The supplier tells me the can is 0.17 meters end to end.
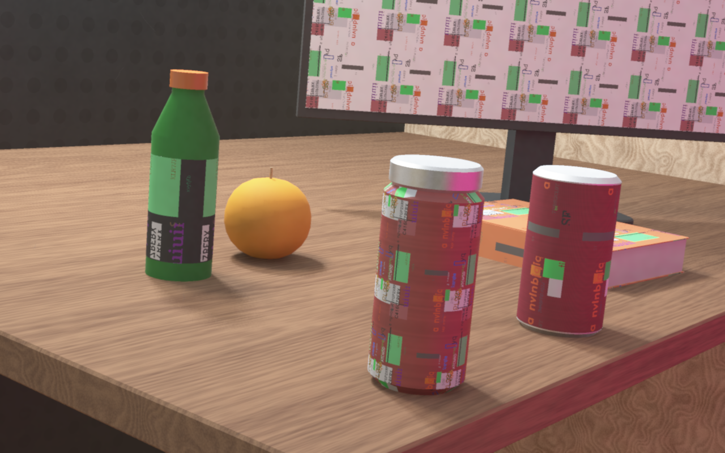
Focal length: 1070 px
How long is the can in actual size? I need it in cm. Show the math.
Actual size ~ 17.0 cm, as given
There's nothing to calculate: the length is 17.0 cm.
